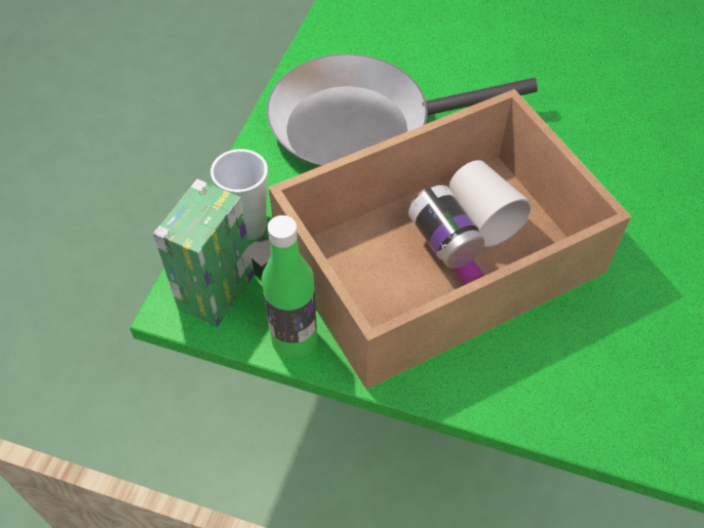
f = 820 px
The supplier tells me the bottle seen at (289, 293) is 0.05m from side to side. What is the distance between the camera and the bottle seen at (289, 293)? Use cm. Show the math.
Physical span ≈ 5.0 cm, as given
Edge pixels: (264, 289), (313, 285)
Apparent span = √((313 - 264)² + (289 - 285)²) = 49 px
Distance = focal length · physical span / apparent span = 820 · 5.0 / 49 = 83.7 cm
